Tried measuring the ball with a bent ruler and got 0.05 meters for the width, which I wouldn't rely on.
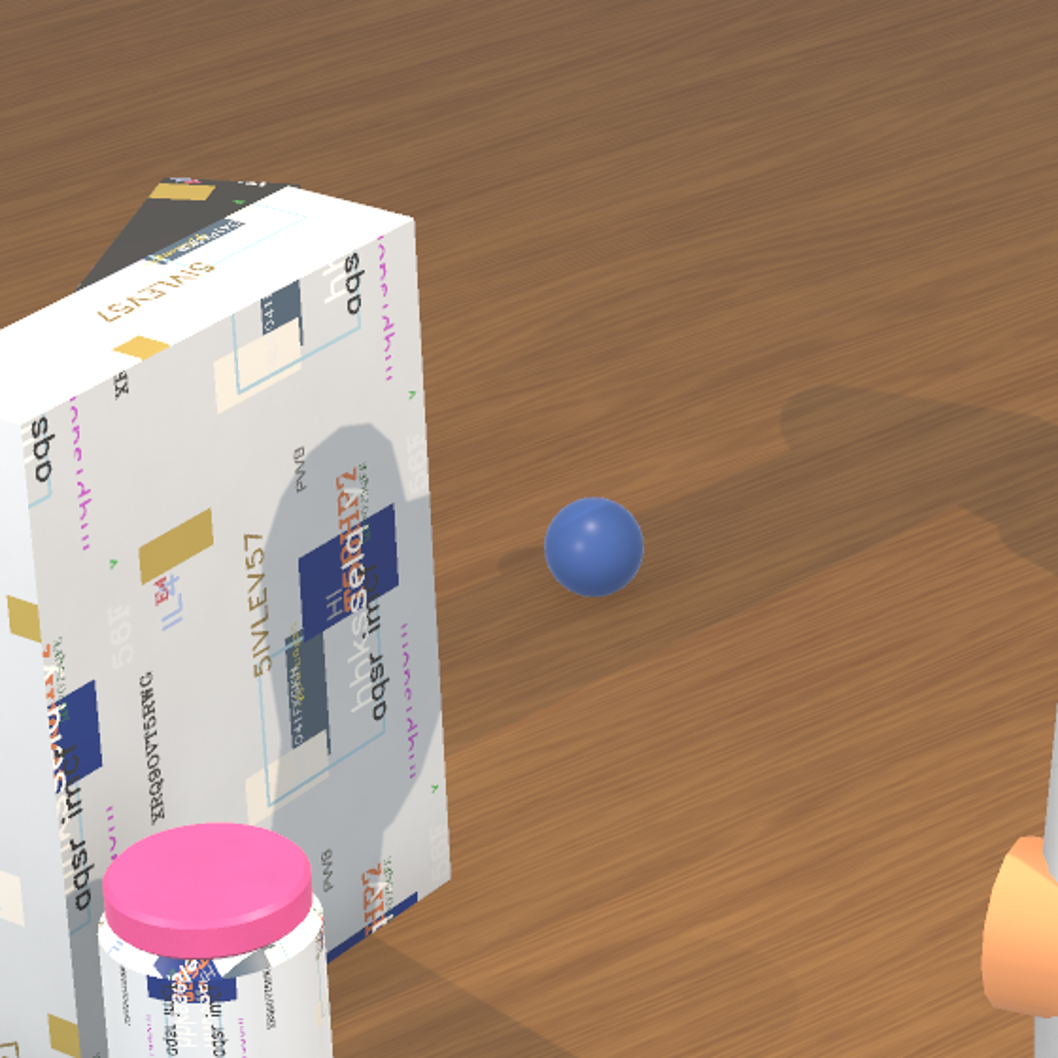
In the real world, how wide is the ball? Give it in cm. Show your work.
Depth ≈ 206.1 cm
Edges: (545, 546), (643, 546)
Span in pixels = 643 − 545 = 98 px
Focal length ≈ 4840 px
Physical span = depth × span in pixels ÷ focal length = 206.1 × 98 ÷ 4840 = 4.2 cm
